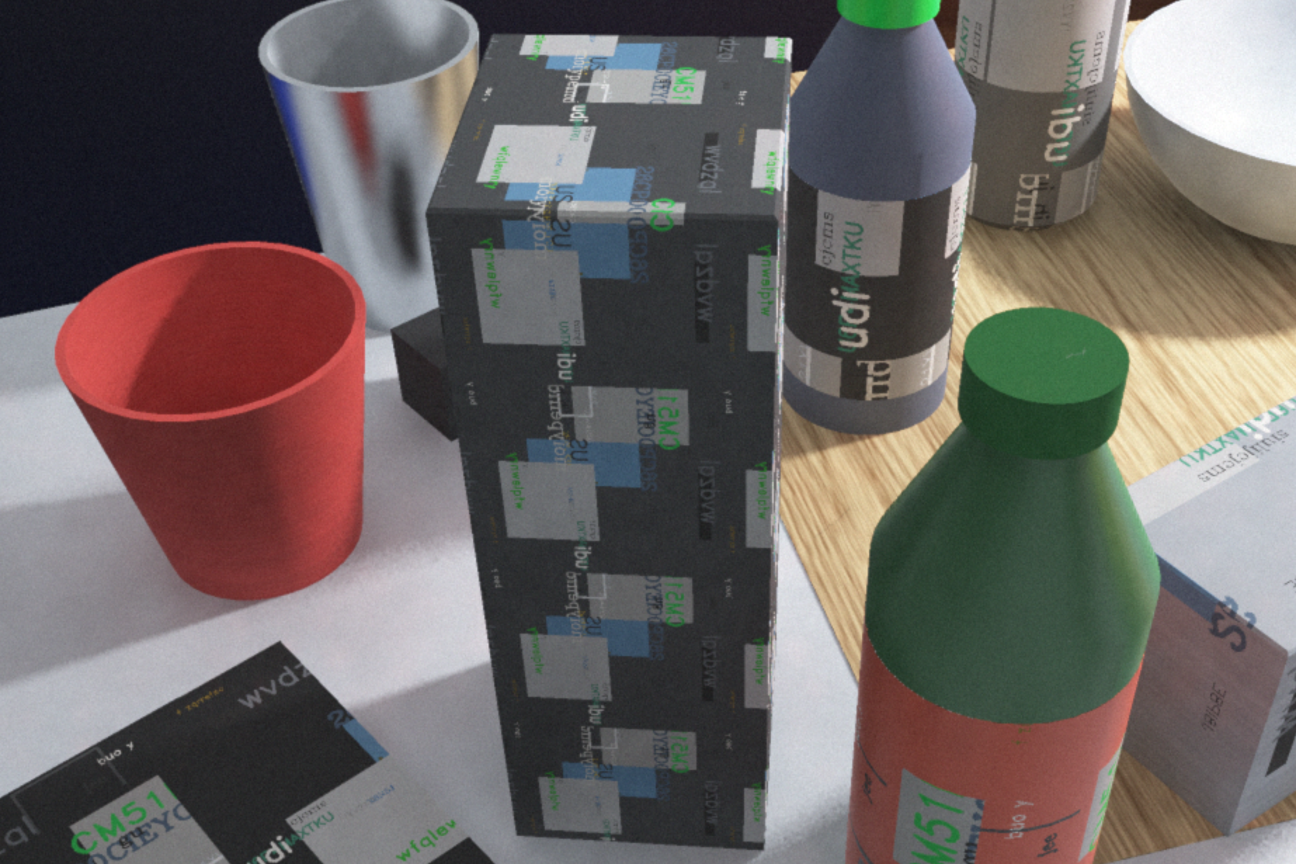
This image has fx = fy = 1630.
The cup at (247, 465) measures 8 cm across.
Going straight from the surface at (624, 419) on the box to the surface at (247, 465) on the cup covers 17 cm.
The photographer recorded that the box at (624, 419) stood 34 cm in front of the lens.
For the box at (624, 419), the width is 7 cm.
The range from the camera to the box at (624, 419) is 34 cm.
